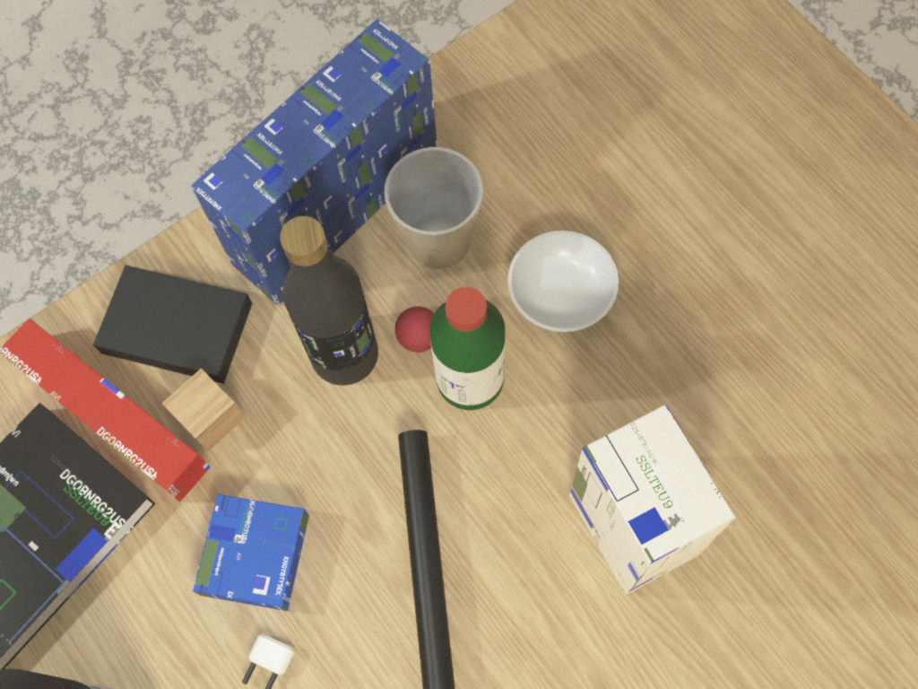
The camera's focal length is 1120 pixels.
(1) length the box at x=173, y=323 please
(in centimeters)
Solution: approximately 11.9 cm
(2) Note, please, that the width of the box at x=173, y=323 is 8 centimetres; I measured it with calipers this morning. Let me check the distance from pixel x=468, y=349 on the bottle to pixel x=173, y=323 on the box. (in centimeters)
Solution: approximately 27.7 cm
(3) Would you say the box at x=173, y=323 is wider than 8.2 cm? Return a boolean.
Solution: false
